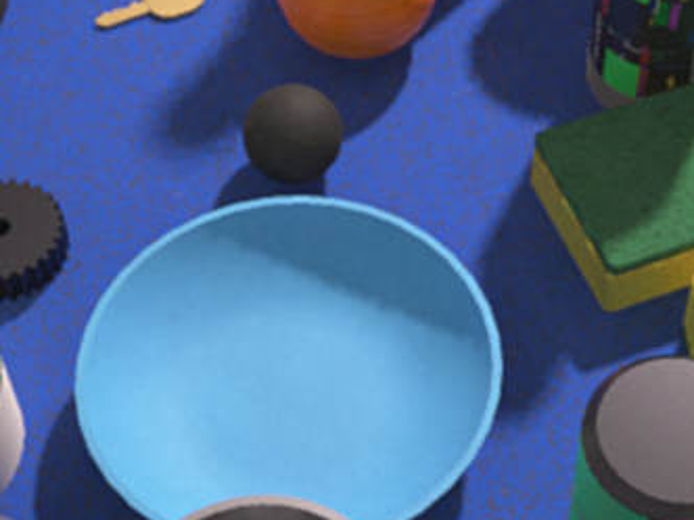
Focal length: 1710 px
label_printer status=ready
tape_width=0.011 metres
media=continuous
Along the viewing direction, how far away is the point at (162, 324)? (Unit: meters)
roughly 0.636 metres
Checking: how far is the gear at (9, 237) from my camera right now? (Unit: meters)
roughly 0.659 metres
